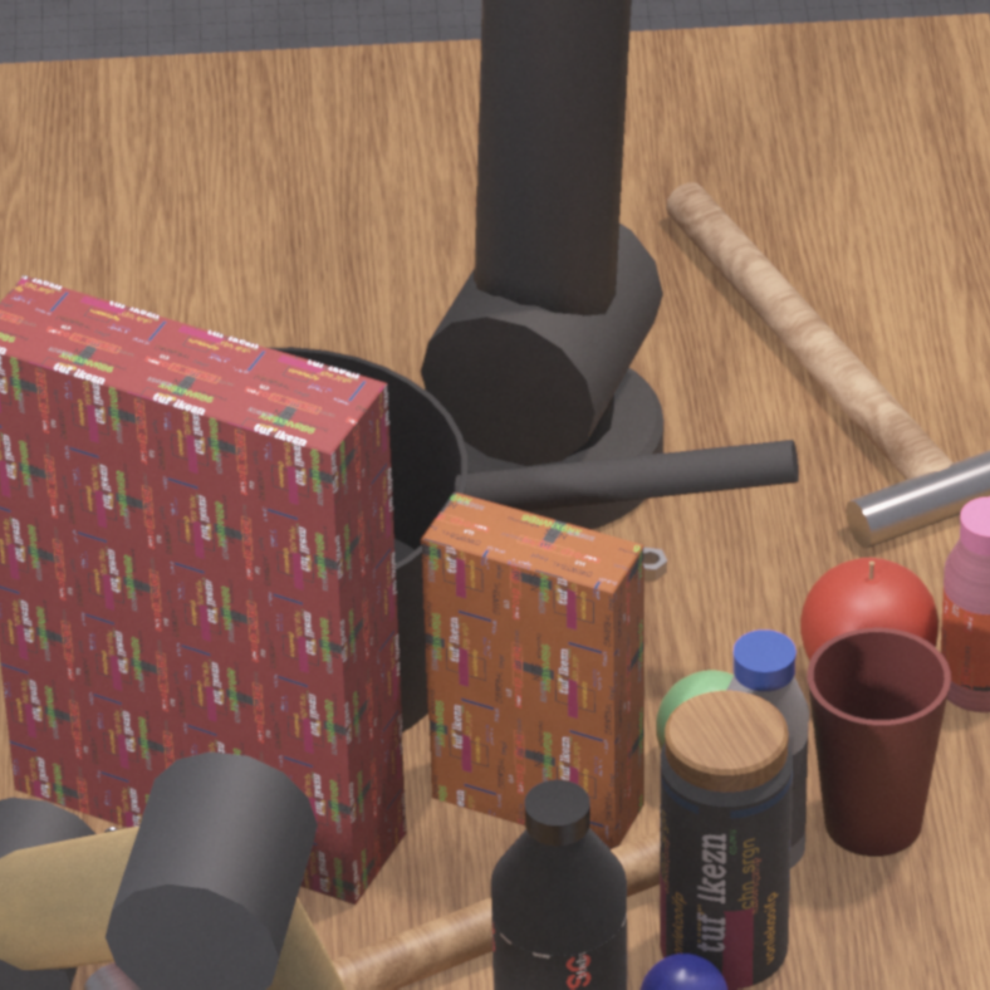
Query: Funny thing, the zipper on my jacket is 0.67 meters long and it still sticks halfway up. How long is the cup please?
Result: 0.11 meters
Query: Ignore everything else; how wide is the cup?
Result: 0.06 meters
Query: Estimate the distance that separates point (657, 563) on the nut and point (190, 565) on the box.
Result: 0.36 meters
